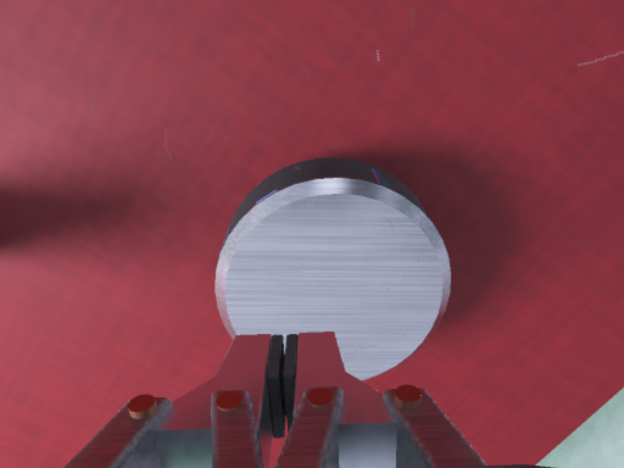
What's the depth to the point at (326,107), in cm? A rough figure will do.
I'd say 19 cm.

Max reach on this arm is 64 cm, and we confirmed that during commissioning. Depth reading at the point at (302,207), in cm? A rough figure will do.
Estimated at 17 cm.

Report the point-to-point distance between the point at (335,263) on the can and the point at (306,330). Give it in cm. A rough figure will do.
Around 3 cm.

